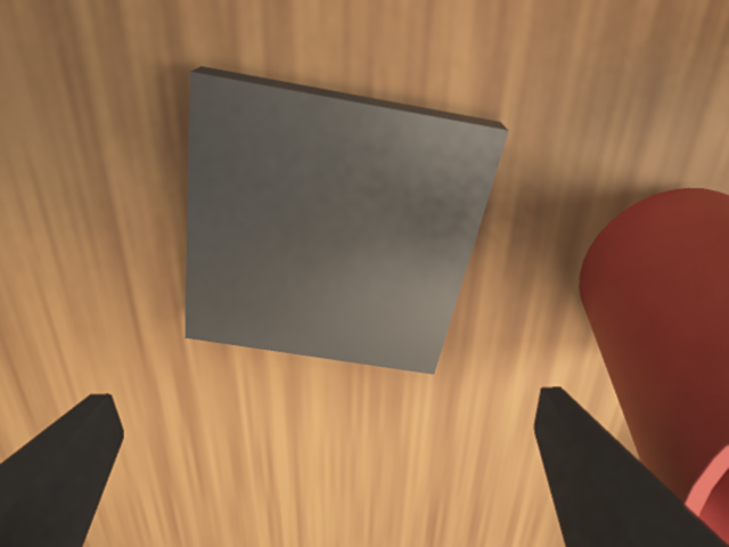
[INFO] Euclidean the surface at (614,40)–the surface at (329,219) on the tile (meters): 0.08
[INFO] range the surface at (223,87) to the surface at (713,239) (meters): 0.112
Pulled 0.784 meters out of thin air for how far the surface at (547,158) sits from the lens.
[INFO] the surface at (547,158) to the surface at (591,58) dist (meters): 0.025
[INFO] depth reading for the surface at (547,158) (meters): 0.14
